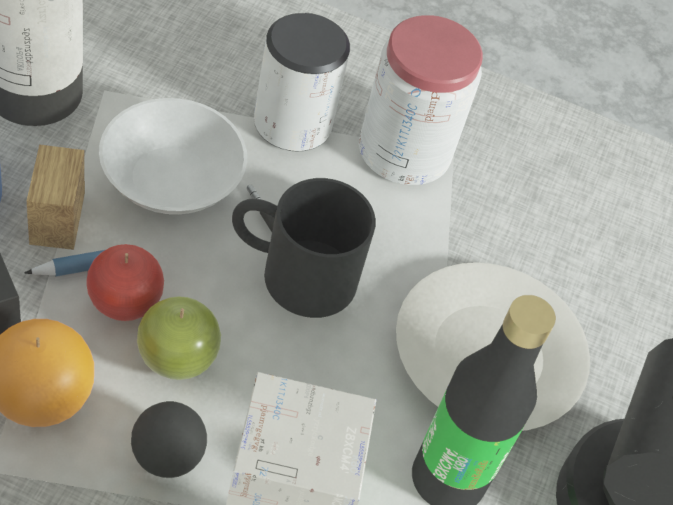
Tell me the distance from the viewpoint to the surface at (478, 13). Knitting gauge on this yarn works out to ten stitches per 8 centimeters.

About 254.9 centimeters

